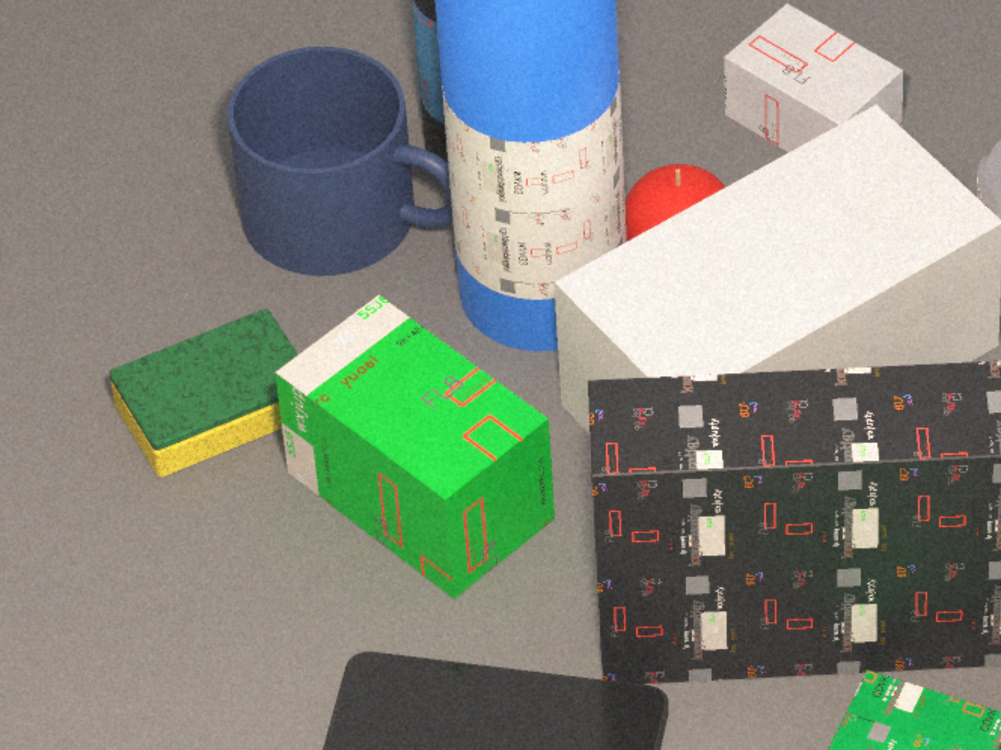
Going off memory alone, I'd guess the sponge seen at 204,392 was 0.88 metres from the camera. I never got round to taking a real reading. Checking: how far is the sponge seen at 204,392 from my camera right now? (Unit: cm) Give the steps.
Real span ≈ 8.5 cm
Edge pixels: (128, 426), (285, 363)
Span in pixels = √((285 − 128)² + (426 − 363)²) = 169 px
Focal length ≈ 4850 px
Distance from the camera = focal length × real span / span in pixels = 4850 × 8.5 / 169 = 243.9 cm
